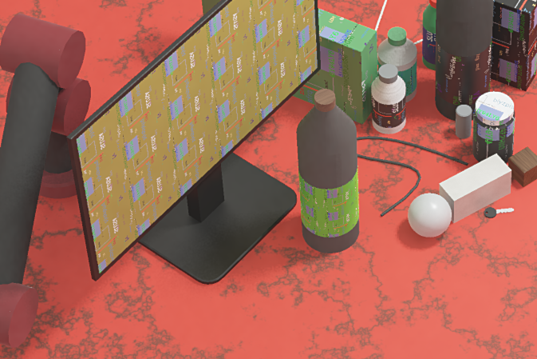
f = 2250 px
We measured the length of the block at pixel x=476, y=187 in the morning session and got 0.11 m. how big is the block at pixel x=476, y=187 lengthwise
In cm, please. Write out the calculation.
Actual span ~ 11.0 cm (as stated)
There's nothing to calculate: the length is 11.0 cm.
